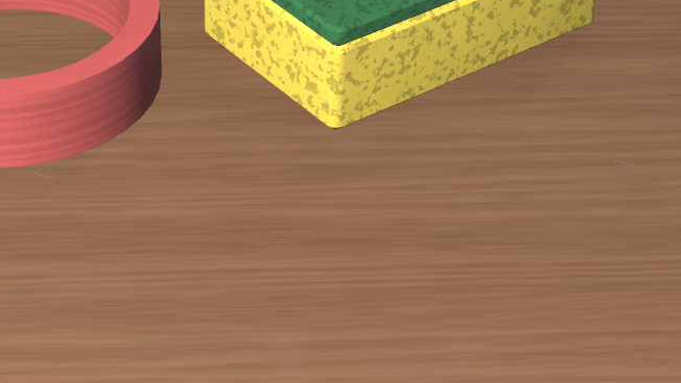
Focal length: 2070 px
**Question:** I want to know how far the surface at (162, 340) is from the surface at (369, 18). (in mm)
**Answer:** 117

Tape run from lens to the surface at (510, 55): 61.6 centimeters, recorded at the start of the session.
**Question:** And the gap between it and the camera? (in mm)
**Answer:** 616

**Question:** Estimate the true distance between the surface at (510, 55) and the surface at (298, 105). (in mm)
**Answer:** 68

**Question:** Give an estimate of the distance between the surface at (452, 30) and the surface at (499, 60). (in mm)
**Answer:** 26

